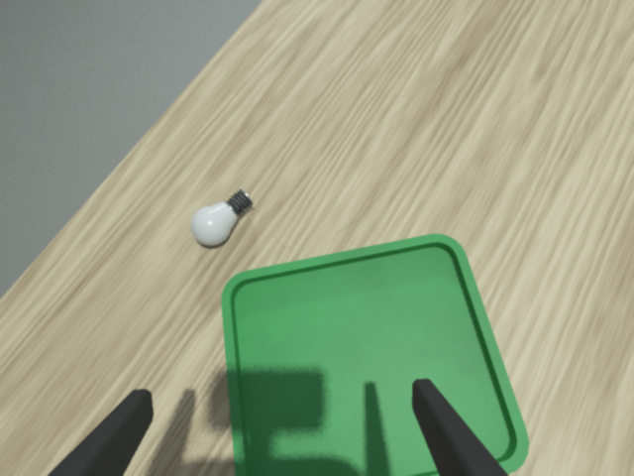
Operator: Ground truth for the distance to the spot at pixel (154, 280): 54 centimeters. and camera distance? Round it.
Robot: 54 centimeters.
